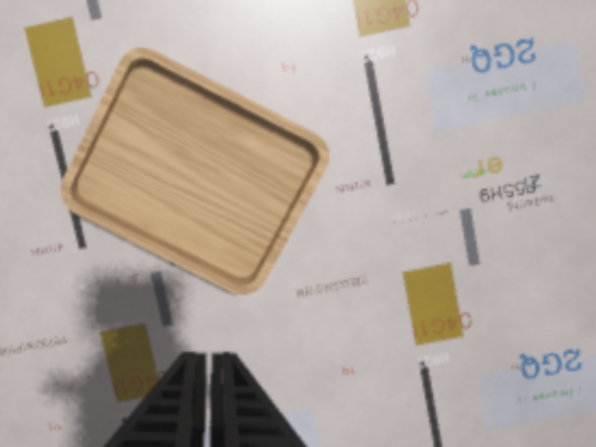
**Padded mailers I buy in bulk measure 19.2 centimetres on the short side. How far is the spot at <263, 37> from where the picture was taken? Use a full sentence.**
The depth of the spot at <263, 37> is 34.2 centimetres.

